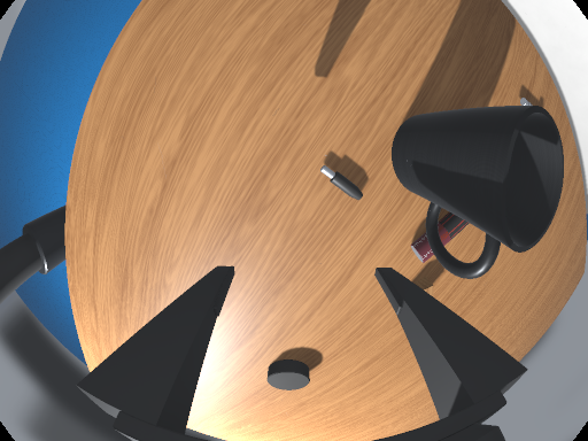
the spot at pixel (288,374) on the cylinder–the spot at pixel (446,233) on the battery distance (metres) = 0.23
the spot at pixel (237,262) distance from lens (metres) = 0.19
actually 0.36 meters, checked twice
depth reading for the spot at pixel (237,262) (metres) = 0.36
